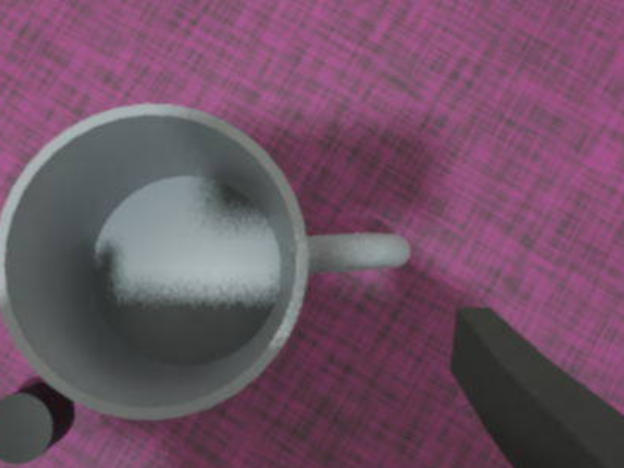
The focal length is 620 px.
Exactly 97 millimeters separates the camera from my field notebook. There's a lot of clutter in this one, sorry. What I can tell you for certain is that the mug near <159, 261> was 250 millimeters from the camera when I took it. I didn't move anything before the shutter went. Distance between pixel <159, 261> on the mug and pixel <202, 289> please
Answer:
21 millimeters.
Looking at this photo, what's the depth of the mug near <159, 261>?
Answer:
250 millimeters.
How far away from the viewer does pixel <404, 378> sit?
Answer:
260 millimeters.
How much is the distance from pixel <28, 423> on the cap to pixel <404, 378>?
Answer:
148 millimeters.
